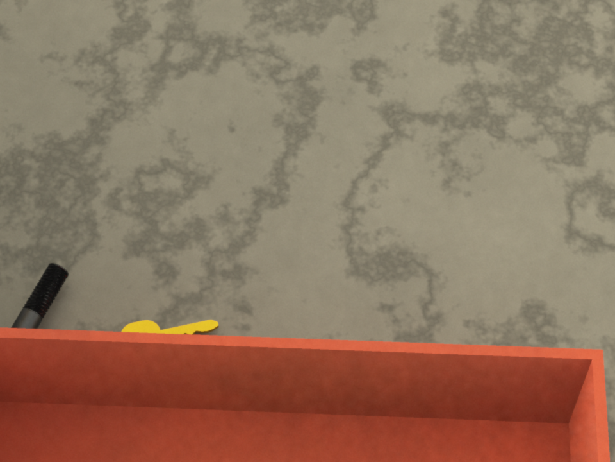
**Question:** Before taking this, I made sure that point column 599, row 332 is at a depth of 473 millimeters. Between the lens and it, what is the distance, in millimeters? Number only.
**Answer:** 473

